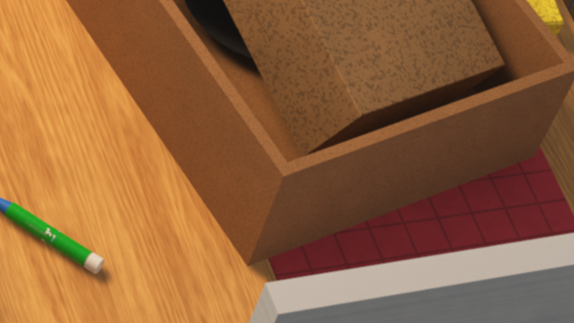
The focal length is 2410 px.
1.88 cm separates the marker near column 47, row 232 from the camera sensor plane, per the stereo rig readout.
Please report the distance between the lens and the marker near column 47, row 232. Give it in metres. It looks closer to 1.88m, so I'd double-check that 1.88 cm.
